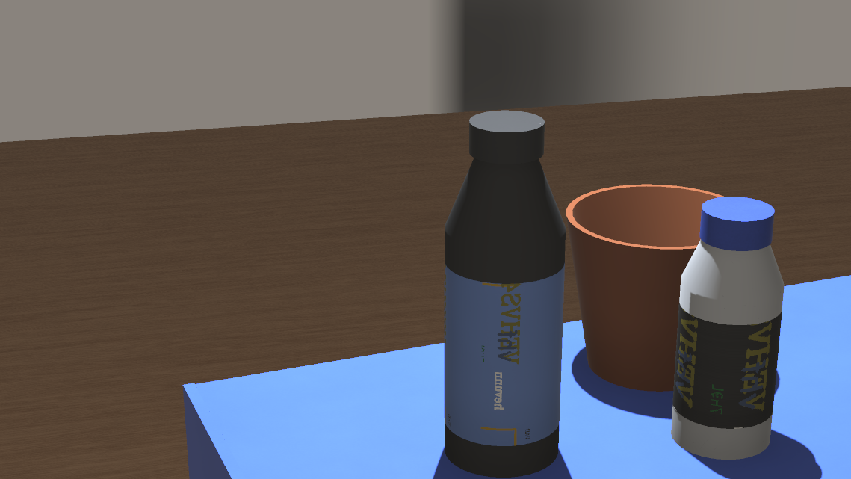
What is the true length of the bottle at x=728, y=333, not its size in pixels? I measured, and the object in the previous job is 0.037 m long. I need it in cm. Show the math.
Depth ≈ 65.5 cm
Opposite edges: (719, 459), (738, 196)
Span in the image = √((738 - 719)² + (459 - 196)²) = 264 px
Focal length ≈ 1540 px
Physical span = depth · span in the image / focal length = 65.5 · 264 / 1540 = 11.2 cm
